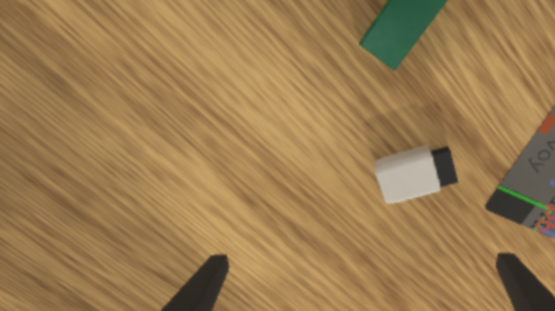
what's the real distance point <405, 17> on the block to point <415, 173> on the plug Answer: 82 mm.
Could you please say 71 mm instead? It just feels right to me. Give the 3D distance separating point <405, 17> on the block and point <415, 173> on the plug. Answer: 82 mm.
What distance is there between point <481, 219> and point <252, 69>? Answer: 164 mm.
